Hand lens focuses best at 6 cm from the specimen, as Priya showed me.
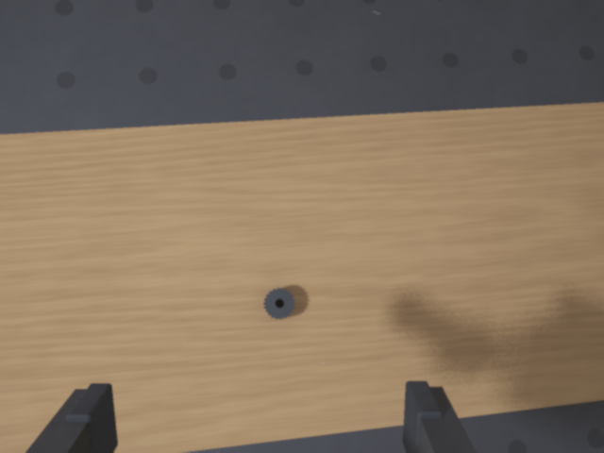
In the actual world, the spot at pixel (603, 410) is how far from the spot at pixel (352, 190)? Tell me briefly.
Close to 22.5 cm.
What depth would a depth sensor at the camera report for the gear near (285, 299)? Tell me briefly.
31 cm.
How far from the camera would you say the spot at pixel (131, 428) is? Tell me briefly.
It's 30.4 cm away.
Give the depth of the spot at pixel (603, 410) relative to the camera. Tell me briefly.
It's 33.3 cm away.
